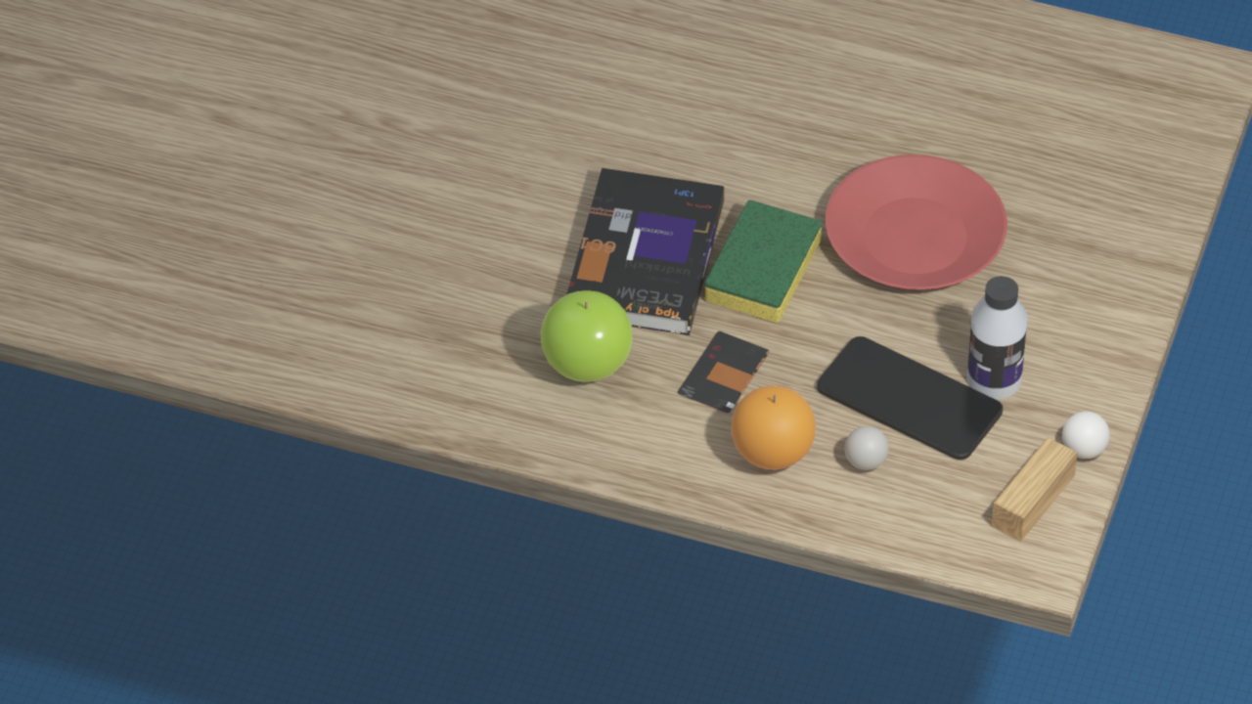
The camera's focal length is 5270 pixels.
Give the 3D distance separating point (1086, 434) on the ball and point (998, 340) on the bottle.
About 0.12 m, straight-line.
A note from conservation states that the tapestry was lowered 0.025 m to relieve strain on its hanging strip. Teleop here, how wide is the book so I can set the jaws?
Around 0.12 m across.
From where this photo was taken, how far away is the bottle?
4.76 m or so.
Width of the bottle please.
That'd be about 0.05 m.
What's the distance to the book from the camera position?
The camera is 4.91 m from the book.
